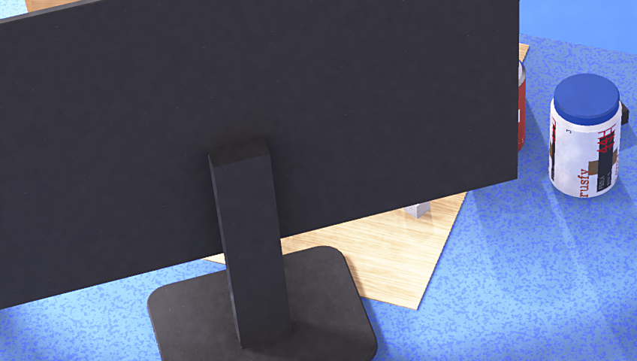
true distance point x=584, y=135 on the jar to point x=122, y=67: 2 feet.
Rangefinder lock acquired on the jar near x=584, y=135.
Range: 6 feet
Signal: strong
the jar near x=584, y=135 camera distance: 6 feet.
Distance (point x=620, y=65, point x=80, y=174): 2 feet.
